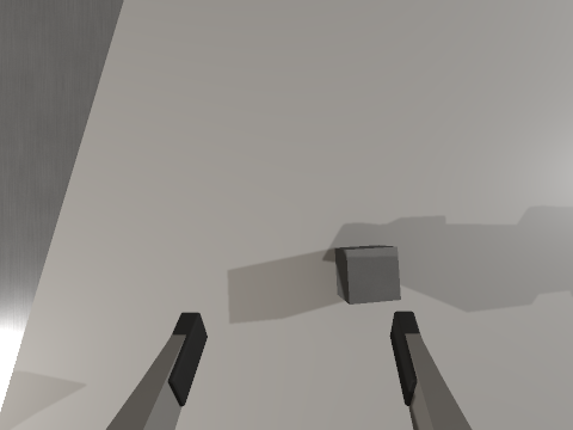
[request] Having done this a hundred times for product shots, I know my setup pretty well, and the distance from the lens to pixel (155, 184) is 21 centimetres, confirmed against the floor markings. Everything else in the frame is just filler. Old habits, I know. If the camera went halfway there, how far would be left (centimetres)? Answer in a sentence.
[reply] That would be 10.5 centimetres.
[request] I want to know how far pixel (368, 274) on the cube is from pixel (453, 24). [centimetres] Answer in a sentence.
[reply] The vector from pixel (368, 274) on the cube to pixel (453, 24) has a length of 20.4 centimetres.
